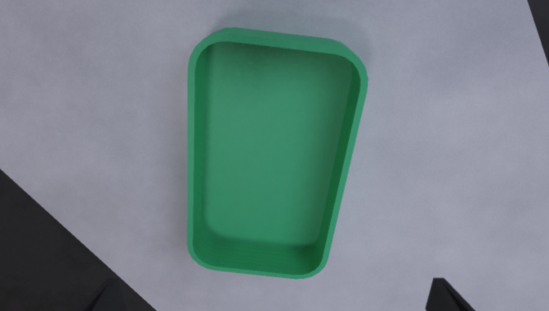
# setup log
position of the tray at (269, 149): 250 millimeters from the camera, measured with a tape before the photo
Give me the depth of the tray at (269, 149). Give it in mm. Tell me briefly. 250 mm, as you mentioned.
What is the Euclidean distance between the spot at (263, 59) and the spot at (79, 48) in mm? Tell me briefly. It comes to 118 mm.
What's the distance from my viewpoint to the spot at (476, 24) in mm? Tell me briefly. That's 216 mm.
